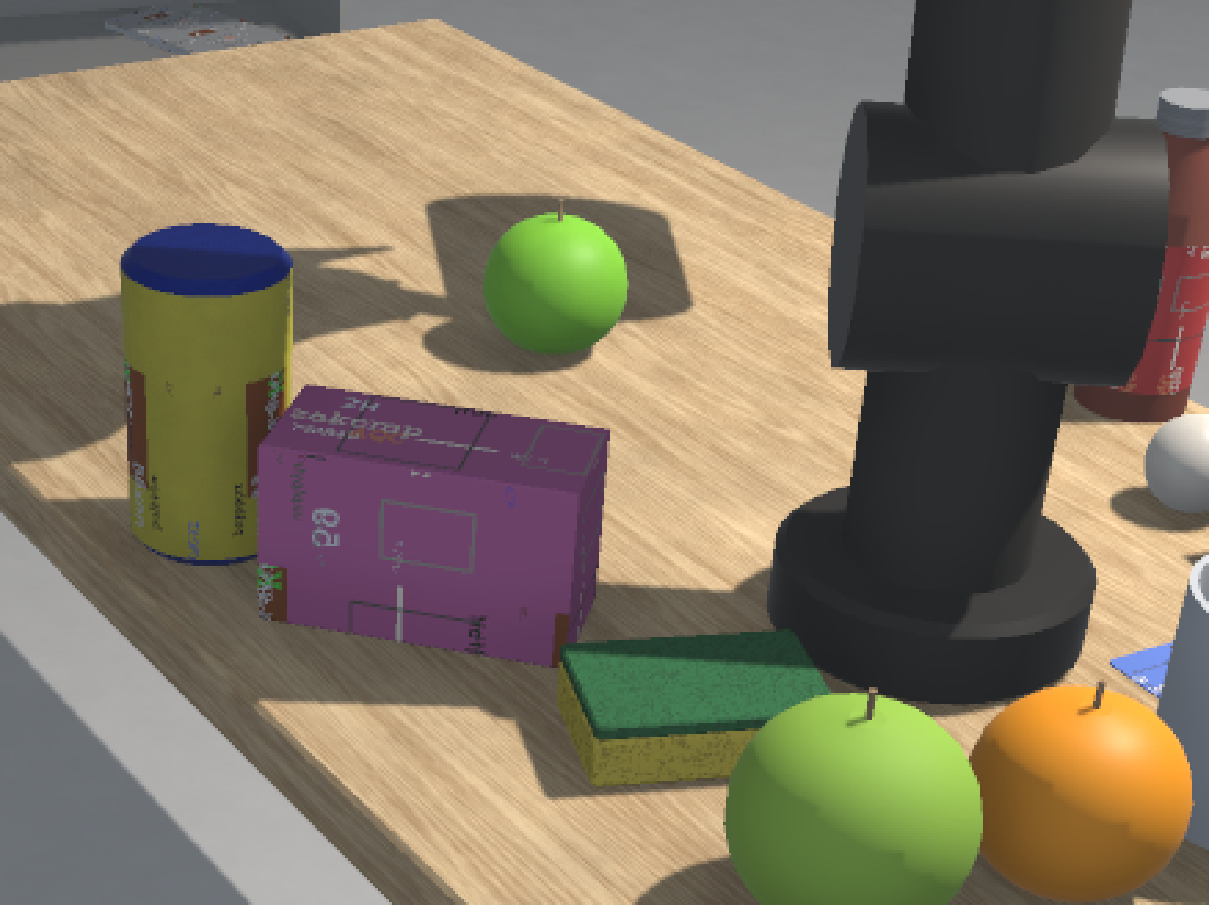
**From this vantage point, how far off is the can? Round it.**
0.92 meters

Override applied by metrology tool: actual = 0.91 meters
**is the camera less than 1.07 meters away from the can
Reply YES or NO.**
YES

